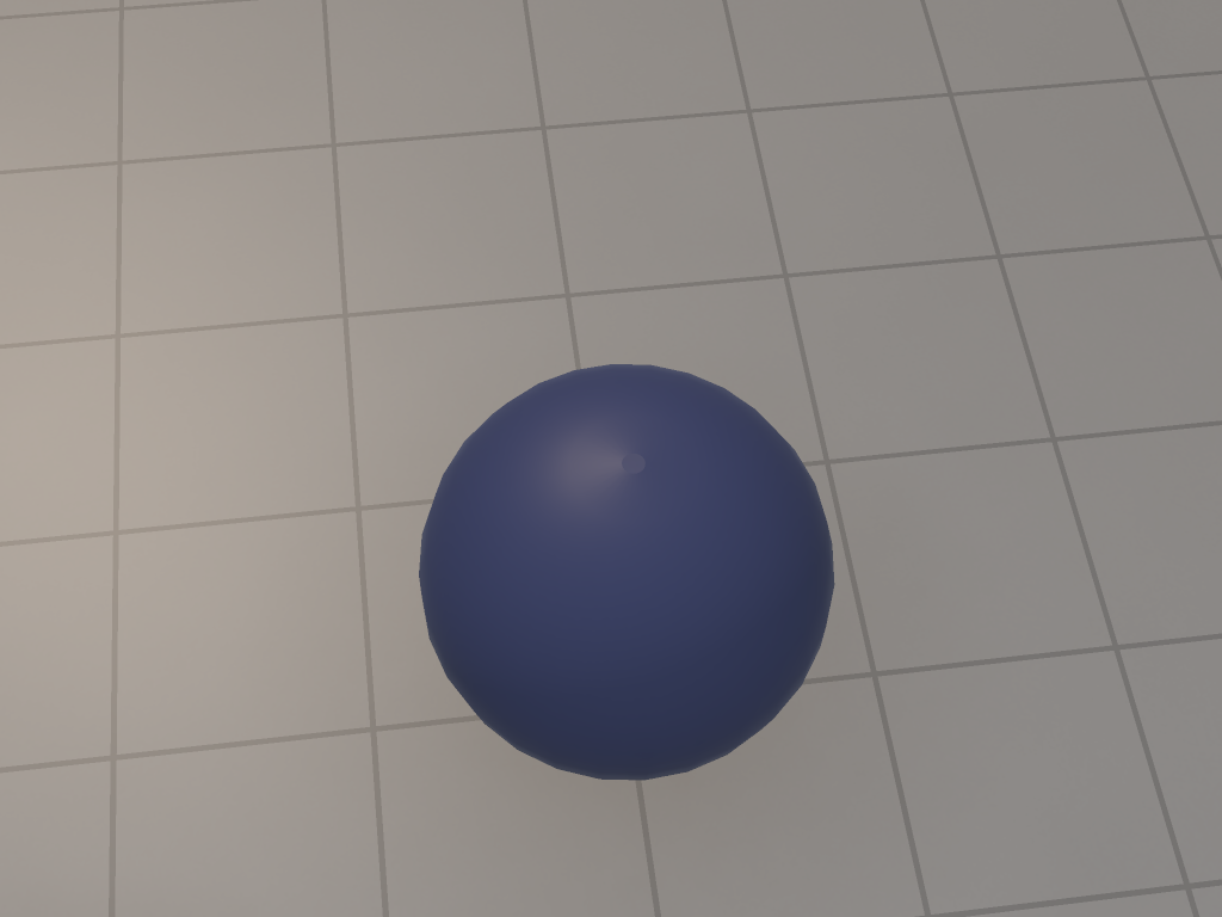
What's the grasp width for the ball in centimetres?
about 5.4 cm
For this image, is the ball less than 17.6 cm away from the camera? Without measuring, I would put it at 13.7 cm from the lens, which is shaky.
no
